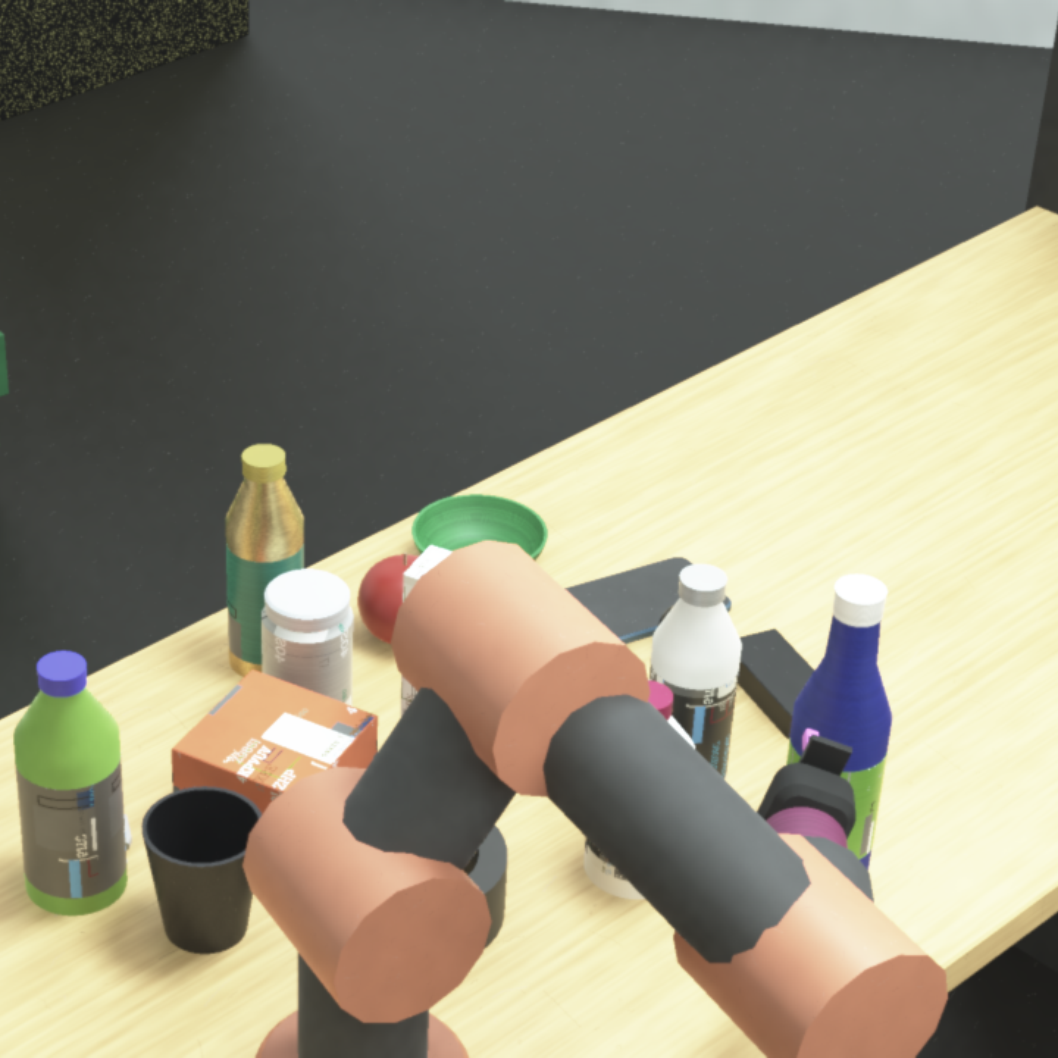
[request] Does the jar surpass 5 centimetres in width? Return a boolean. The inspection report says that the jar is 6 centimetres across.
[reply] true
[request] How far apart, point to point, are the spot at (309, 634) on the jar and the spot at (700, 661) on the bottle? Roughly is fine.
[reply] I get 26 centimetres.
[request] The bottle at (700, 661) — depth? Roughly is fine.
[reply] The depth is 162 centimetres.
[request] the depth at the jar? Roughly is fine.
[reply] That's 171 centimetres.
